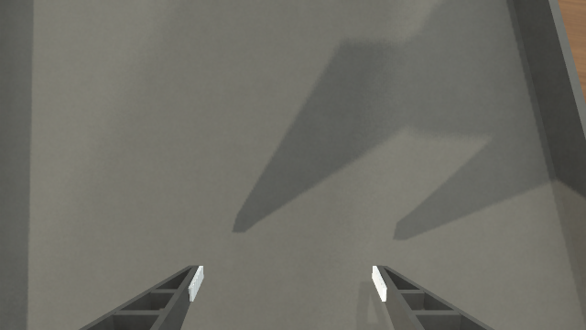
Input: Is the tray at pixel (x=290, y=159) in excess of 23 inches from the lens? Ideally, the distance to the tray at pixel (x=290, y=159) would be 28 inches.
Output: no
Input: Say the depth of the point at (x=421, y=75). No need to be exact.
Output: around 6 inches
